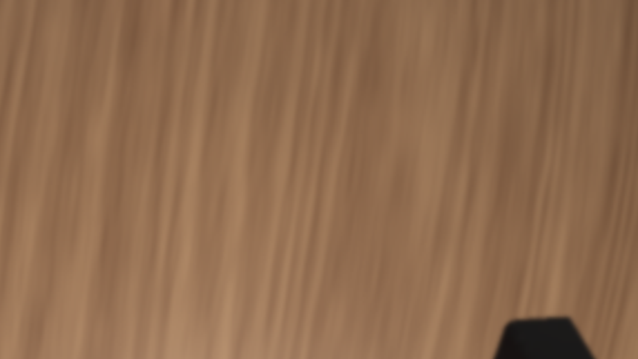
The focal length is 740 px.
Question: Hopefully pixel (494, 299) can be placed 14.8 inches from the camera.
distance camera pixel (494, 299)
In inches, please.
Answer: 15.4

